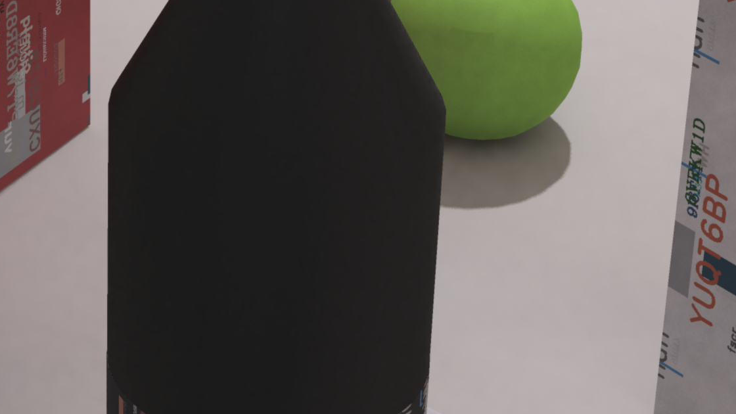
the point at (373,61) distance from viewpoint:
821 mm.
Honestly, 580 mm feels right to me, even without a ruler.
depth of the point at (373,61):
821 mm.
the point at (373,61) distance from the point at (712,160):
281 mm.
